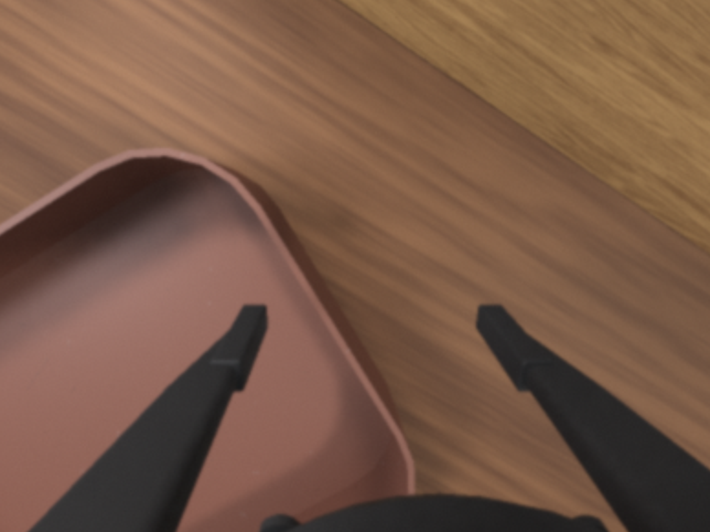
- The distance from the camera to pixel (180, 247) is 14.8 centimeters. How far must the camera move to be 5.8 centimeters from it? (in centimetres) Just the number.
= 9
